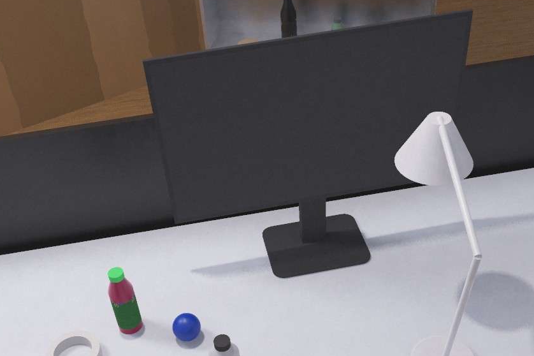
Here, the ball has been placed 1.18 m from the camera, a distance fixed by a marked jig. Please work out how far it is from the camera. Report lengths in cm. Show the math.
Distance from the camera ≈ 118.0 cm (your figure)
Answer: 118.0 cm
